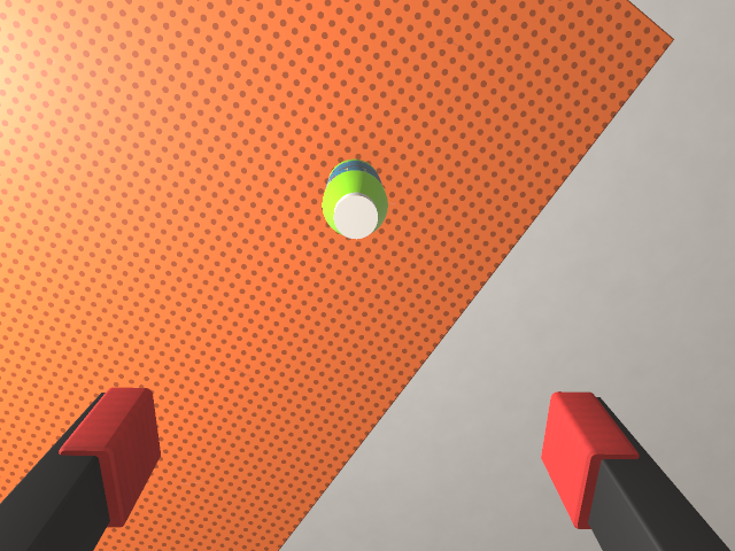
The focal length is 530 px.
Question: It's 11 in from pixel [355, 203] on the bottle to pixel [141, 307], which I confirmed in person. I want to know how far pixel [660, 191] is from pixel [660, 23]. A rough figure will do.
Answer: approx. 13 in

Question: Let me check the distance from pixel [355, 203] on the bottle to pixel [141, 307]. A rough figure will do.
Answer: 11 in

